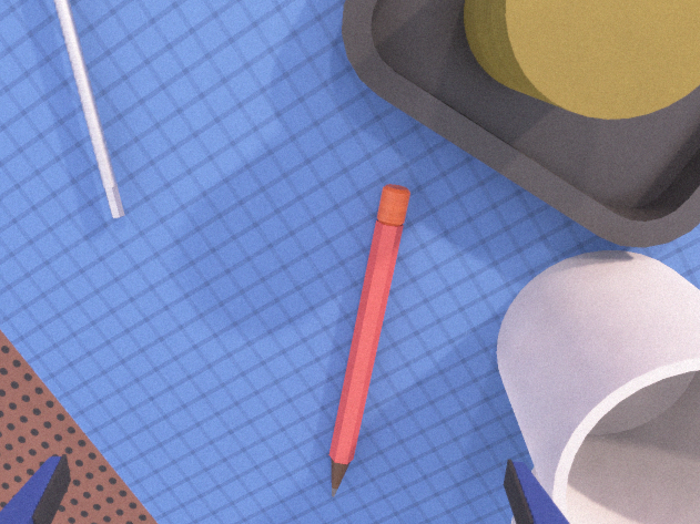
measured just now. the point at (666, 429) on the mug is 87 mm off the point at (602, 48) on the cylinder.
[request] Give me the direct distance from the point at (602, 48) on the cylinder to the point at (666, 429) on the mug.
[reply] 87 mm
